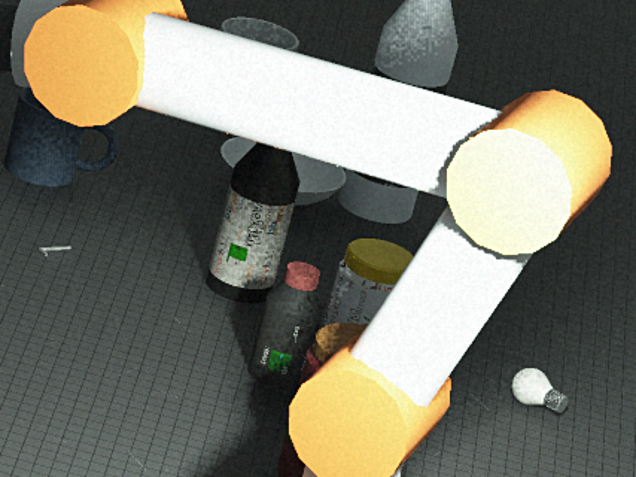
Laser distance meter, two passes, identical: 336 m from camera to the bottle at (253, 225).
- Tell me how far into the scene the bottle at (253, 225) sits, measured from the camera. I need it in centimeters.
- 336 m can't be right. It looks like about 336 cm.
